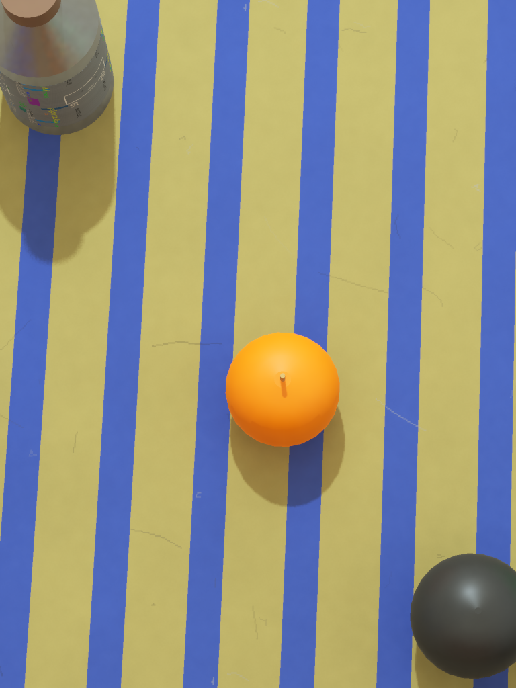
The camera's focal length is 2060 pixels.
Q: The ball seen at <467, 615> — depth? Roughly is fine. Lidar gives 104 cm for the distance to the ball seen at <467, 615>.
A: 104 cm.
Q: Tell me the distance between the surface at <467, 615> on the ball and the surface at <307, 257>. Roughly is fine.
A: 23 cm.
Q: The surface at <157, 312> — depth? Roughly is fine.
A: 114 cm.
